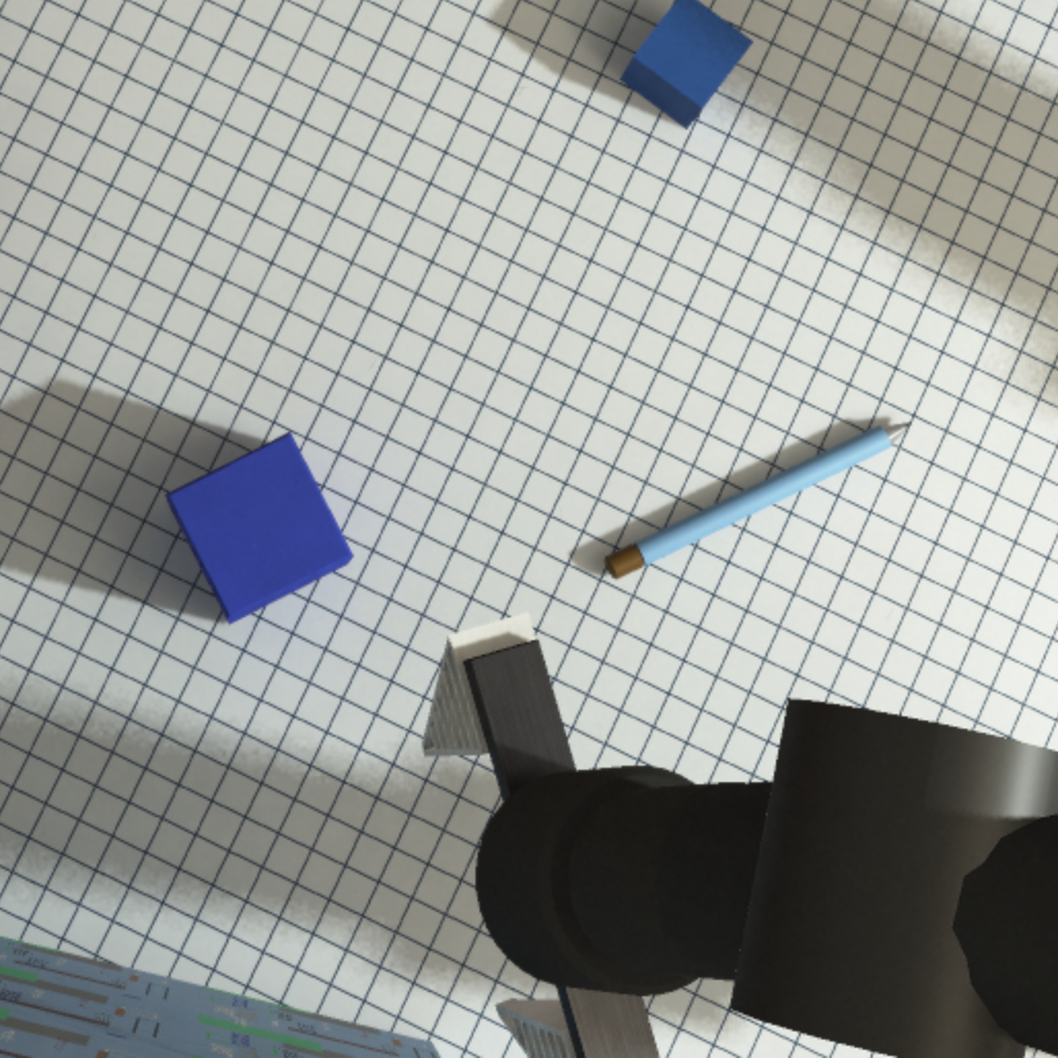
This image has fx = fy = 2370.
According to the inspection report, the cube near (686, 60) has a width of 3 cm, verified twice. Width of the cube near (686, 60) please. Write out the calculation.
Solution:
Actual size = 3.0 cm (given)
No estimate is needed, so the answer is 3.0 cm.
